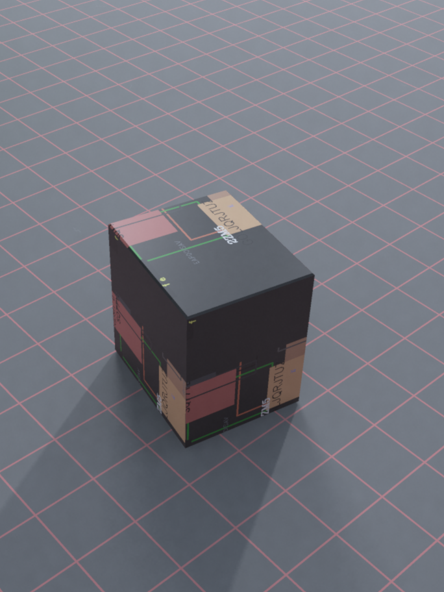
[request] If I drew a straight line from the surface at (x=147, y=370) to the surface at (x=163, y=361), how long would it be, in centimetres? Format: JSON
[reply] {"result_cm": 2.5}
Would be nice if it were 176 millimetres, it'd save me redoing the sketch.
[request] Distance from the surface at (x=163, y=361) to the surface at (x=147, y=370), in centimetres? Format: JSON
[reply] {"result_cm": 2.5}
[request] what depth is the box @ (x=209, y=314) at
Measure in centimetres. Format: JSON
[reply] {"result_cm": 34}
